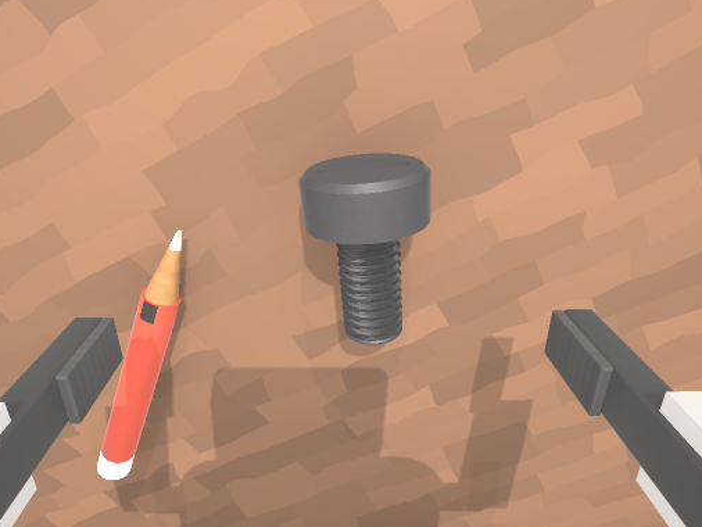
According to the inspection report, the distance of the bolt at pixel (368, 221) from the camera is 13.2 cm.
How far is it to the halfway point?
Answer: 6.6 cm
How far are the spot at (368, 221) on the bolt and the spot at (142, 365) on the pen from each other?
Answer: 11.3 cm
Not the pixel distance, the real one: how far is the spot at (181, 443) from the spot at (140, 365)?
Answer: 5.8 cm
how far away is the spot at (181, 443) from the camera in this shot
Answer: 22 cm
